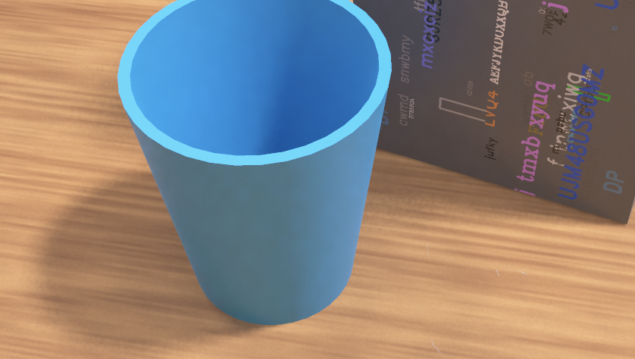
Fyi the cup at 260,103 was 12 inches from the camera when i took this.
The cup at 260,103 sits 12 inches from the camera.
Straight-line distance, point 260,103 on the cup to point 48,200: 3.1 inches.
